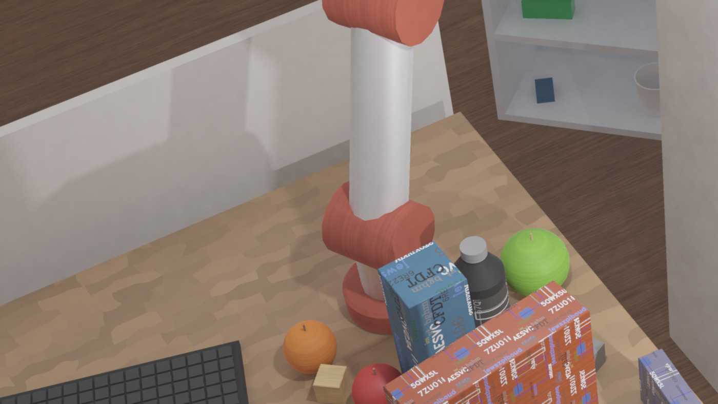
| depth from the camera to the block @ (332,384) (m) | 1.67 |
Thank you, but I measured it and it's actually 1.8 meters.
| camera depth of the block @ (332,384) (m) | 1.8 |
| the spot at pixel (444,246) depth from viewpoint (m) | 1.99 |
